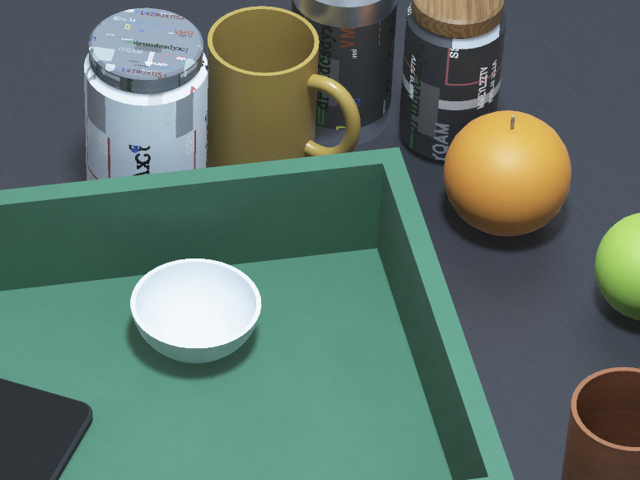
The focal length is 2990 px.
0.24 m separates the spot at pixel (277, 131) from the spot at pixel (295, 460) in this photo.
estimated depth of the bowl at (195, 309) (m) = 1.79
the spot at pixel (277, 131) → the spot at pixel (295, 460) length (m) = 0.24
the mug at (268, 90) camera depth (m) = 1.82
